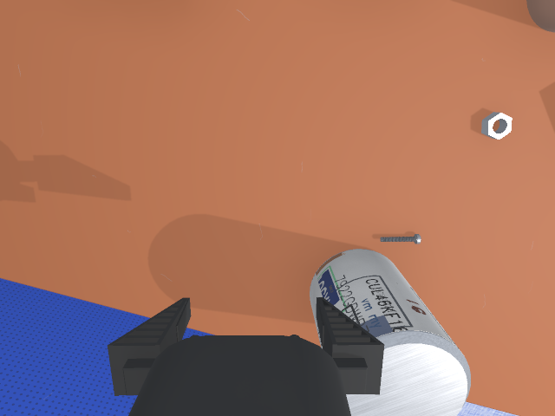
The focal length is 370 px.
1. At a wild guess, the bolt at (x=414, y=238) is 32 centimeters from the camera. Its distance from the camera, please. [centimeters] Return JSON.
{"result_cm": 28}
